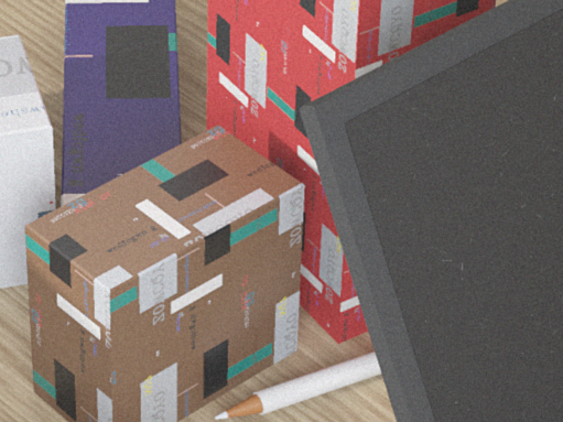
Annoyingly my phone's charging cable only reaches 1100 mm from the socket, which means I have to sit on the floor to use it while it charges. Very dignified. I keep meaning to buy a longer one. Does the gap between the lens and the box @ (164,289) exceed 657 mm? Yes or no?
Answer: yes
